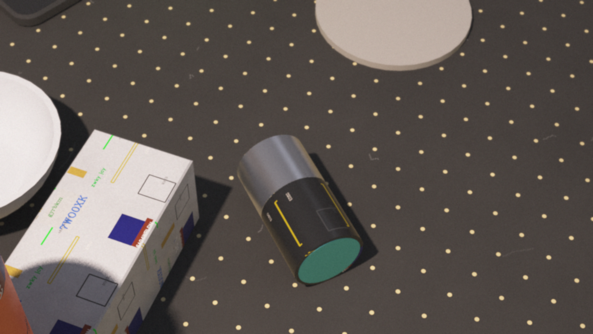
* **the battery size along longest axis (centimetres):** 6.8
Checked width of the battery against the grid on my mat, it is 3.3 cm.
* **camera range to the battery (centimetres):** 43
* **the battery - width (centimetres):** 3.3
